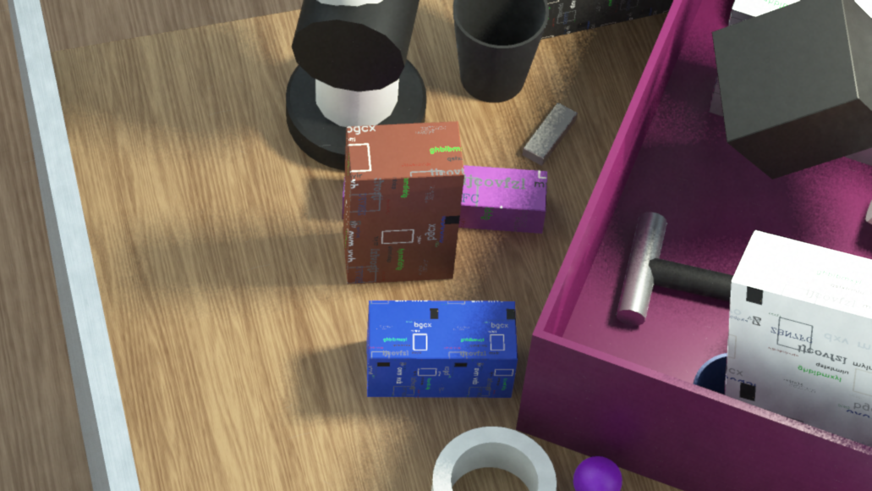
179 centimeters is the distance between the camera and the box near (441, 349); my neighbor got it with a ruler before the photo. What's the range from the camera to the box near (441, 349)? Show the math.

Distance from the camera ≈ 179.0 cm (given)
There's nothing to calculate: the depth is 179.0 cm.
